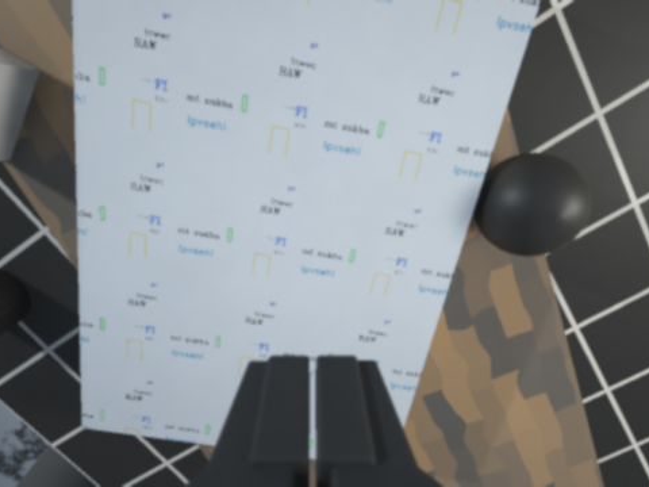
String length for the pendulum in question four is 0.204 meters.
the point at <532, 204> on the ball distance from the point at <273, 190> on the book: 0.096 meters
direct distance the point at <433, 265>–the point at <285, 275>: 0.062 meters
